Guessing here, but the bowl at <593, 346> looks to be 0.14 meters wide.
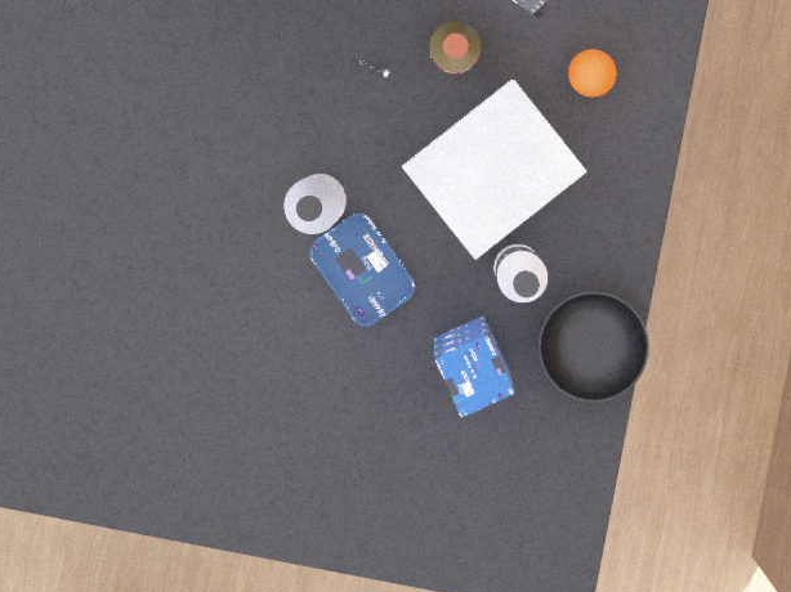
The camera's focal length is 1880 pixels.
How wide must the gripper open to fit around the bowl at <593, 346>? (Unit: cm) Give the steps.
Depth ~ 235.4 cm
Edges: (554, 308), (632, 385)
Apparent size = sqrt((632 - 554)**2 + (385 - 308)**2) = 110 px
Physical size = depth * apparent size / focal length = 235.4 * 110 / 1880 = 13.8 cm
